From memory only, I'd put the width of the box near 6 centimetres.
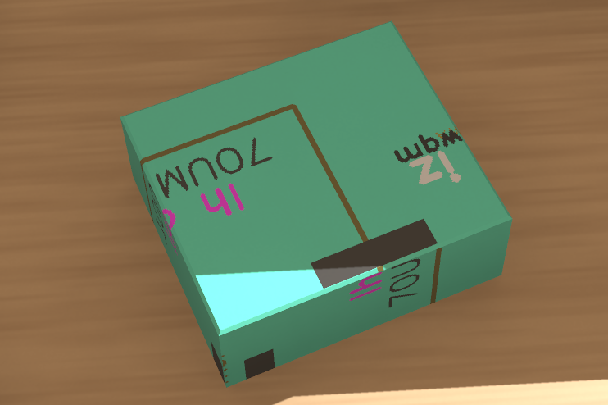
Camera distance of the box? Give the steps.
Real size ≈ 8.0 cm
Edge pixels: (167, 254), (461, 134)
Size in the image = sqrt((461 - 167)^2 + (254 - 134)^2) = 318 px
Focal length ≈ 1430 px
Depth = focal length * real size / size in the image = 1430 * 8.0 / 318 = 36.0 cm
